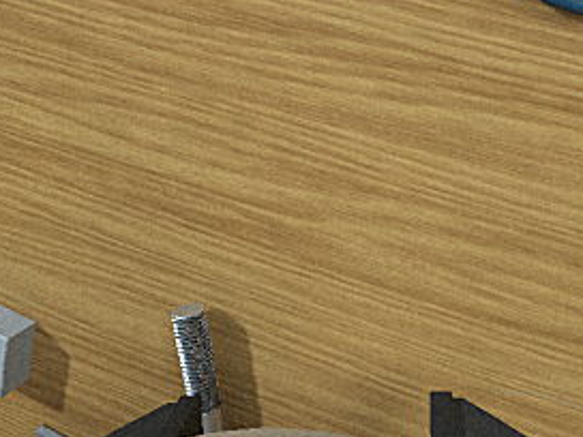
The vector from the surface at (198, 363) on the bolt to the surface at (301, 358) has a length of 30 mm.
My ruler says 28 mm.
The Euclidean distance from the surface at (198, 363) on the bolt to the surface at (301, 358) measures 28 mm.
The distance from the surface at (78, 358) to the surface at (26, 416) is 35 mm.
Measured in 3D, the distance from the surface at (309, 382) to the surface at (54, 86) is 108 mm.
